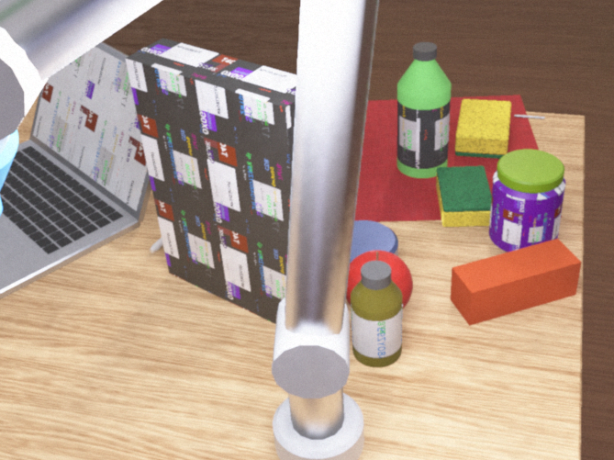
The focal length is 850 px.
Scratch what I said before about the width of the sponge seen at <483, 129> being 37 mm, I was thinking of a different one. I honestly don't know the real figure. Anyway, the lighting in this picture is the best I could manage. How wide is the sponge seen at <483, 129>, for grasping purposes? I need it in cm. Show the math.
Distance: about 118.6 cm
Edge pixels: (458, 126), (508, 130)
Apparent size = sqrt((508 - 458)^2 + (130 - 126)^2) = 50 px
Actual size = distance * apparent size / focal length = 118.6 * 50 / 850 = 7.0 cm
